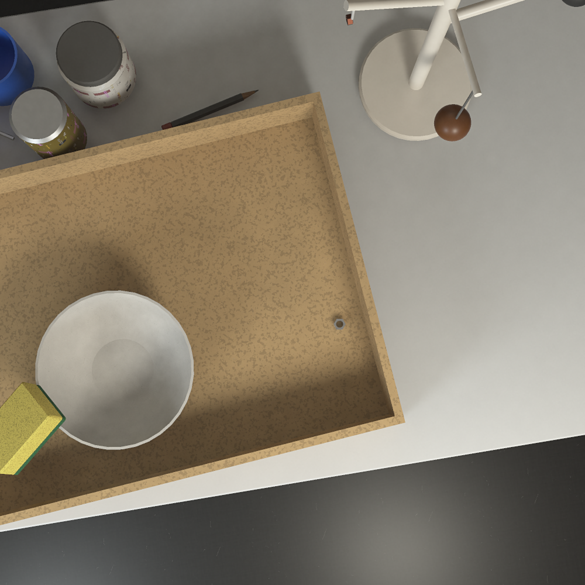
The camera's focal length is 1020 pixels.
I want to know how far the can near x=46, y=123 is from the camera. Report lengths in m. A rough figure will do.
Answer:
1.15 metres.
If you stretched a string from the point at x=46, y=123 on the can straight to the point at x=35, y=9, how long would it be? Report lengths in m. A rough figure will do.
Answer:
0.48 metres.
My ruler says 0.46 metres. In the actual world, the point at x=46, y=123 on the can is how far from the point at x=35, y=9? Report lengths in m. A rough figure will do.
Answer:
0.46 metres.
